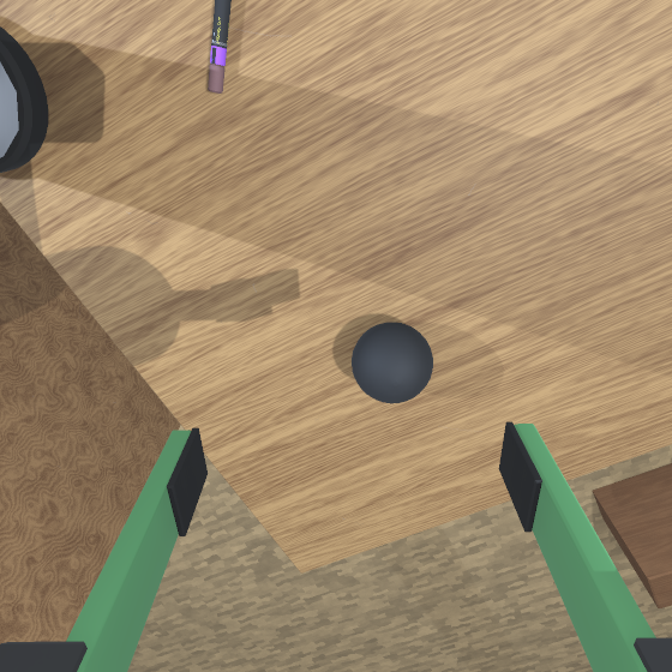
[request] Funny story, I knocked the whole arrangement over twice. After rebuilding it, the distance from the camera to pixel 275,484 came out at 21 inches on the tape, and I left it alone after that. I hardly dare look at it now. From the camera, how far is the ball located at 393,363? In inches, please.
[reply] approximately 15.2 inches
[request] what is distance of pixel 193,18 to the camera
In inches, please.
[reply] approximately 13.5 inches
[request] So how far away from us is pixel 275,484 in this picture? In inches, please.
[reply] 21 inches
